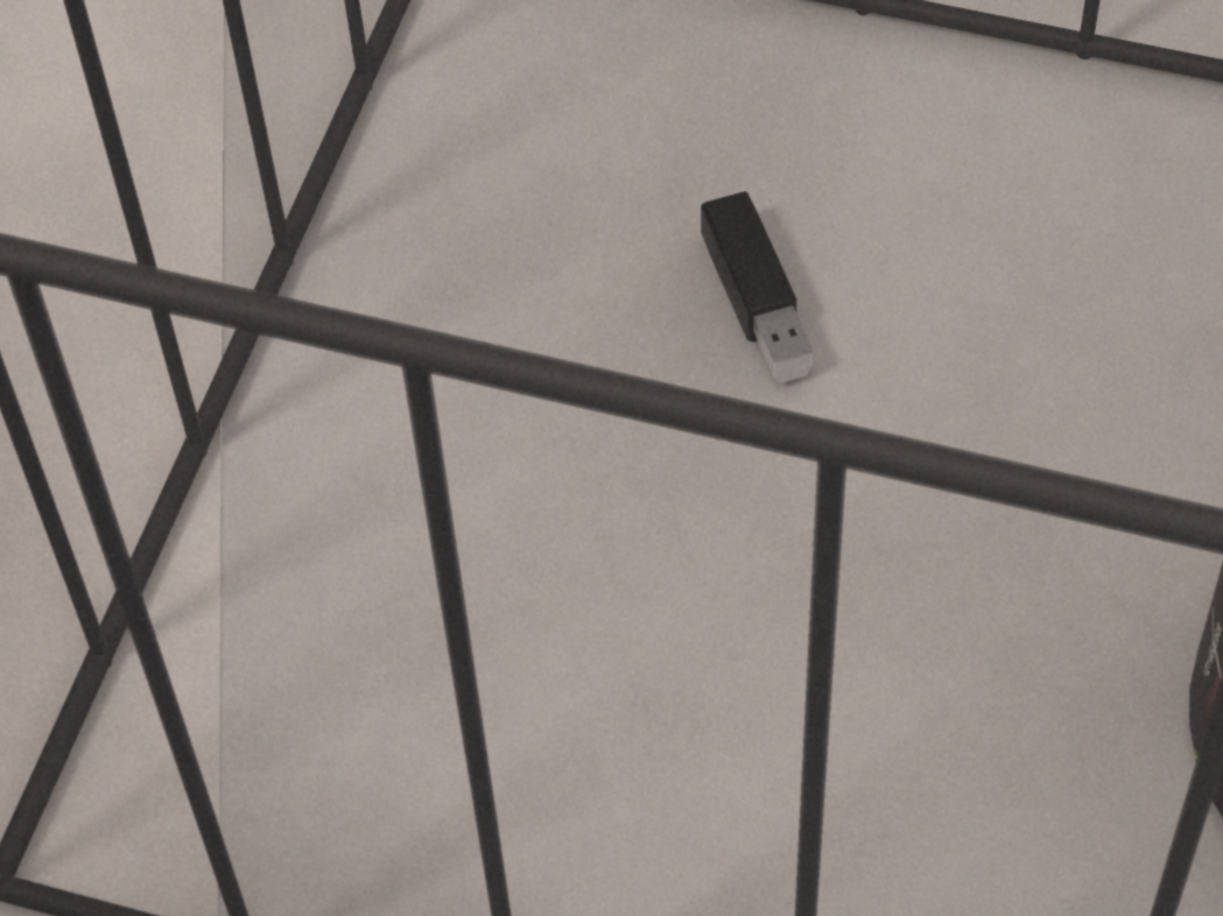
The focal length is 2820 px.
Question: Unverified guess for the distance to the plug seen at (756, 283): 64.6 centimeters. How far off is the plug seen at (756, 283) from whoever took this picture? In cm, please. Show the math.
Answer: Real size ≈ 1.2 cm
Edges: (730, 299), (786, 275)
Size in pixels = sqrt((786 - 730)^2 + (299 - 275)^2) = 61 px
Distance = focal length * real size / size in pixels = 2820 * 1.2 / 61 = 55.5 cm
